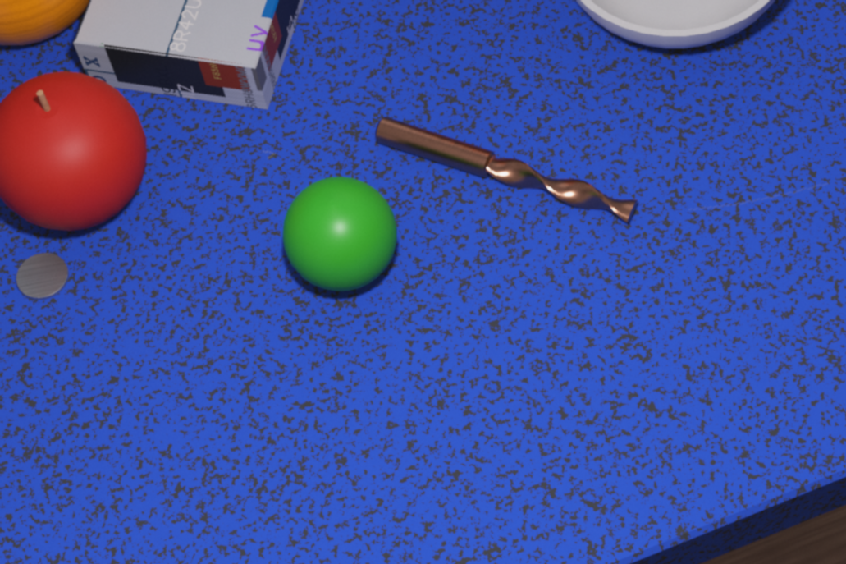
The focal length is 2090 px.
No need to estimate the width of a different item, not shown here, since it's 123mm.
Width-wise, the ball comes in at 42mm.
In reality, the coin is 20mm wide.
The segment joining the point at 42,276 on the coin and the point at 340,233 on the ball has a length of 127mm.
